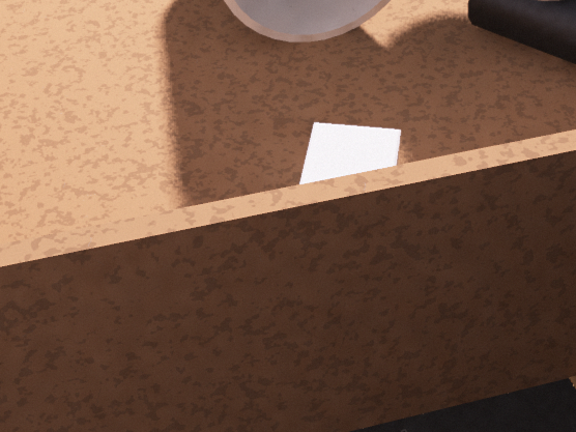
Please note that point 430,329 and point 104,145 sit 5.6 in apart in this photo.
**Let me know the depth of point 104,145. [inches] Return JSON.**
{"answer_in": 13.5}

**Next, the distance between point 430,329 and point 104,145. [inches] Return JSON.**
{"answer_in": 5.6}

